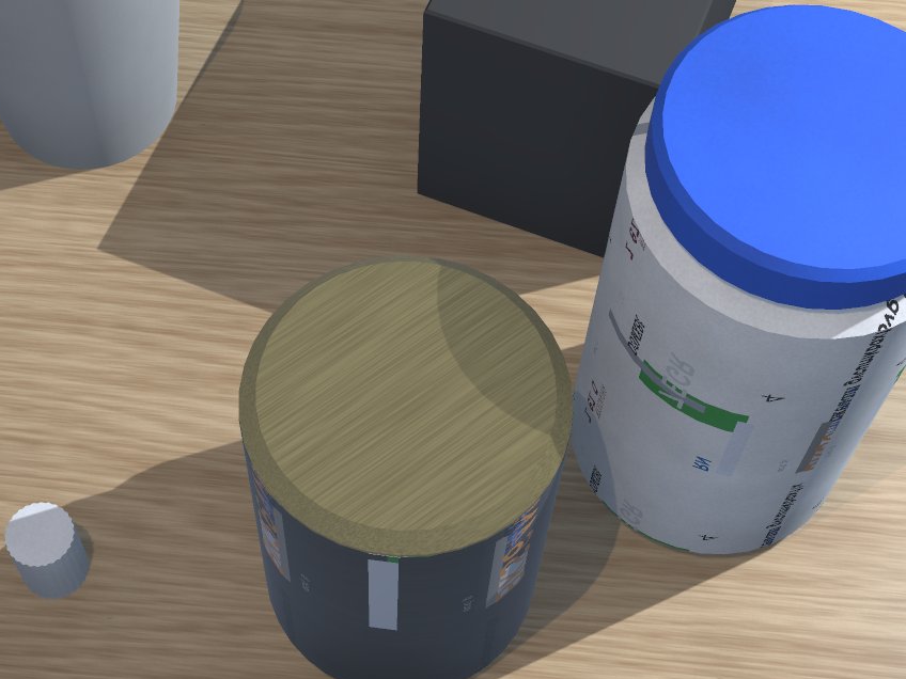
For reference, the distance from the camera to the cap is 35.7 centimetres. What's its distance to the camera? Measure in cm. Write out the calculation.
Distance ≈ 35.7 cm (from the question)
There's nothing to calculate: the depth is 35.7 cm.
